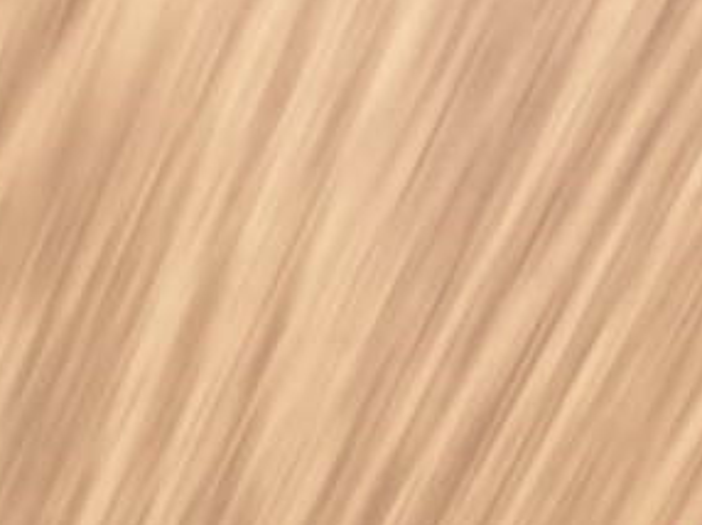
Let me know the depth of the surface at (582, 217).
197mm

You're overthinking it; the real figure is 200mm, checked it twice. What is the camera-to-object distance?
200mm

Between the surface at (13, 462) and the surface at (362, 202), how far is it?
87mm

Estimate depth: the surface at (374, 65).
184mm

